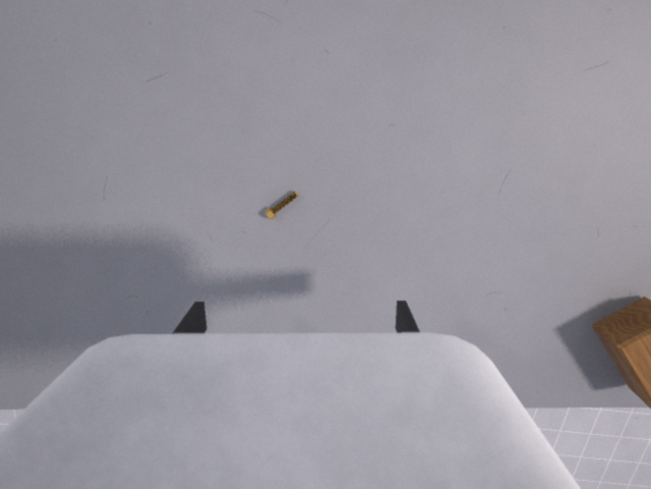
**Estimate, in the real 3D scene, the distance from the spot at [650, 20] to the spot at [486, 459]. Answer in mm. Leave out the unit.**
192

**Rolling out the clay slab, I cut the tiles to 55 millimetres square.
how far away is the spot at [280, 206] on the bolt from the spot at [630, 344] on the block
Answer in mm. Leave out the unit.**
174

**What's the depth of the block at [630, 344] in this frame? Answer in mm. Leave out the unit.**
185

